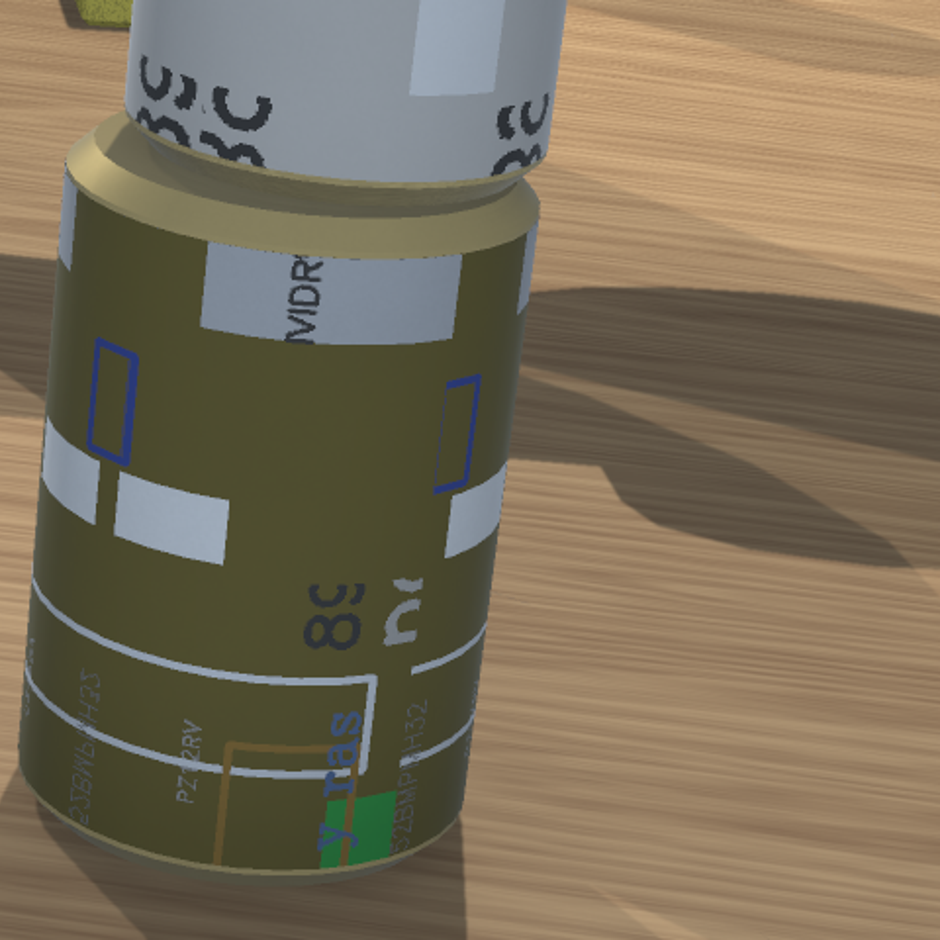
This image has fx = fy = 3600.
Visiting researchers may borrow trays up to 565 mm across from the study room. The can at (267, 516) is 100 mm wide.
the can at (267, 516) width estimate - 100 mm
